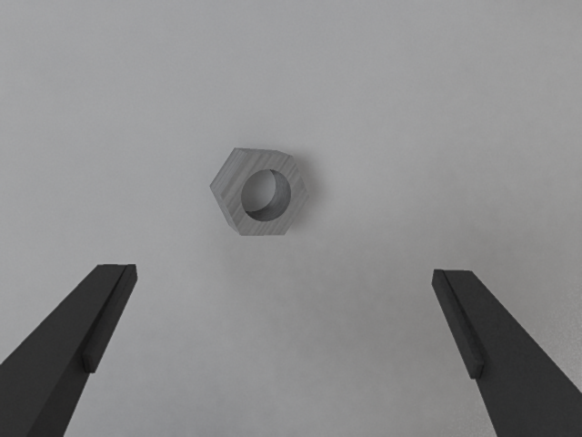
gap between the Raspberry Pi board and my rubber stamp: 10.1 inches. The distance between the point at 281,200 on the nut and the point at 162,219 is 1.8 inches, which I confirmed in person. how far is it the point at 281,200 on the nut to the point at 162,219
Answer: 1.8 inches
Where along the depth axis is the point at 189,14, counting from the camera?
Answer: about 7.2 inches
